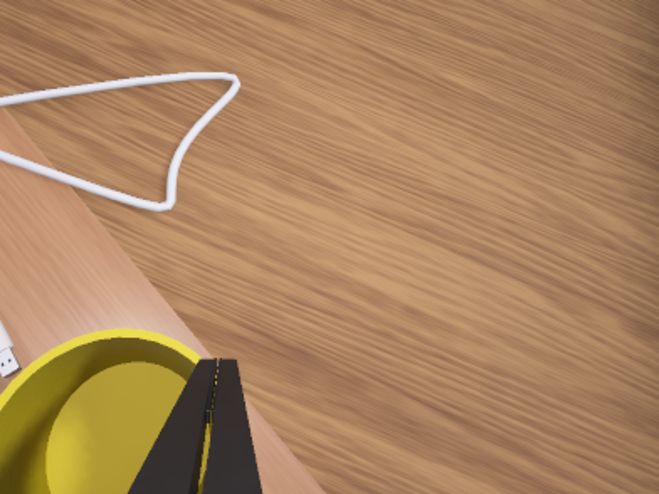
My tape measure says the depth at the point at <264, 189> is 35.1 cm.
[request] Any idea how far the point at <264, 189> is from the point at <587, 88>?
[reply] 43.6 cm
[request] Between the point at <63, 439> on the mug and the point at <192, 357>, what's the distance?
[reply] 13.3 cm
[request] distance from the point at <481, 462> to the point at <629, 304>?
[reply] 22 cm
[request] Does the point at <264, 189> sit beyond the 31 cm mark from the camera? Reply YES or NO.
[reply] YES
